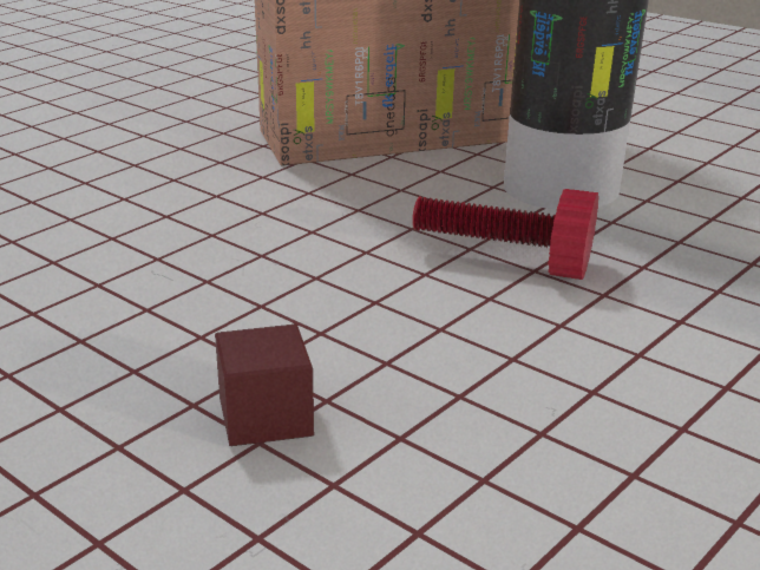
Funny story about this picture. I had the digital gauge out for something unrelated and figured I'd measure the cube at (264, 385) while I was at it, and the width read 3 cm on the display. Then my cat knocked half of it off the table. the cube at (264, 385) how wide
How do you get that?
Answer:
Real span = 3.0 cm (from the question)
Answer: 3.0 cm
